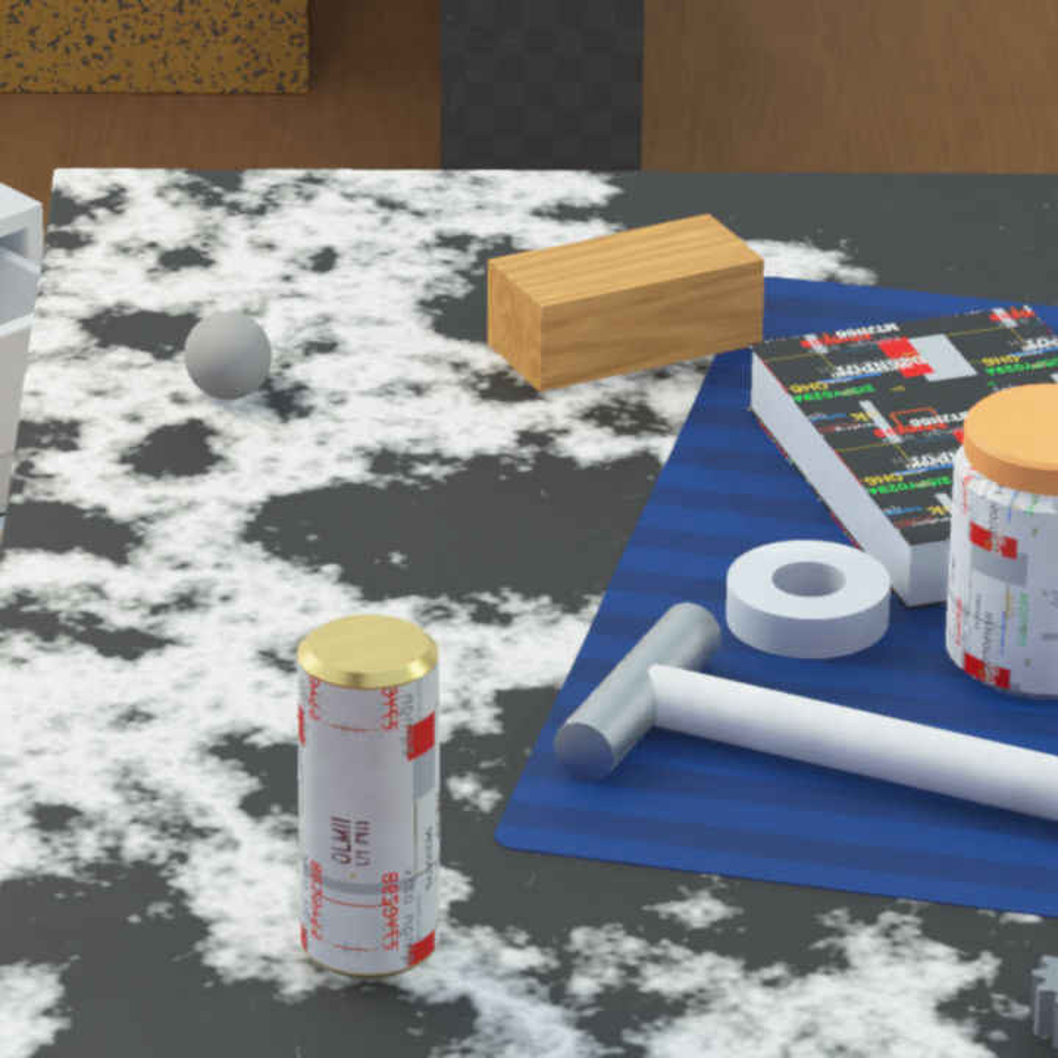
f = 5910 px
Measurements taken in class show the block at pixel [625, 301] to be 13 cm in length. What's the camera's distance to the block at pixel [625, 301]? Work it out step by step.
Physical span = 13.0 cm (from the question)
Edges: (488, 331), (763, 274)
Span in pixels = √((763 − 488)² + (331 − 274)²) = 281 px
Depth = focal length × physical span / span in pixels = 5910 × 13.0 / 281 = 273.4 cm
